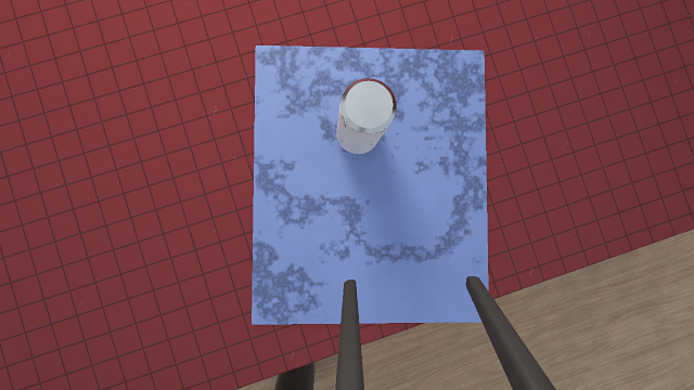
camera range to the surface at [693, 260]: 1.182 m
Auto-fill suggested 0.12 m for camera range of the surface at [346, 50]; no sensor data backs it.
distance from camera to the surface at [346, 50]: 0.536 m
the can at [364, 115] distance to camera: 0.396 m
